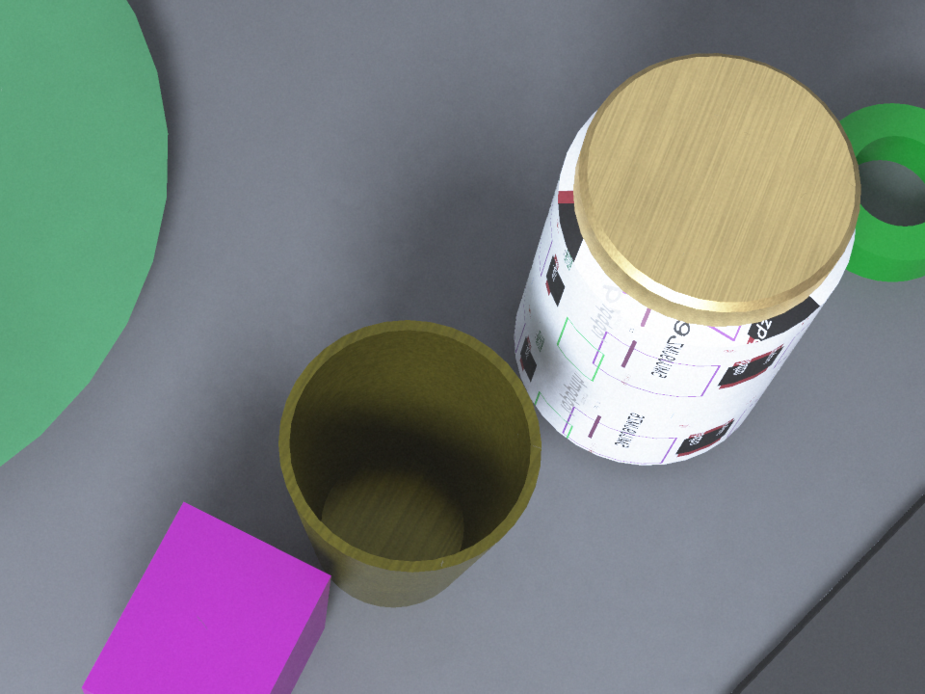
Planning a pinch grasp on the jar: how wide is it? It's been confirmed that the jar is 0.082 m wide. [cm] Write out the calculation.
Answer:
True span ≈ 8.2 cm (from the question)
So the width is 8.2 cm.
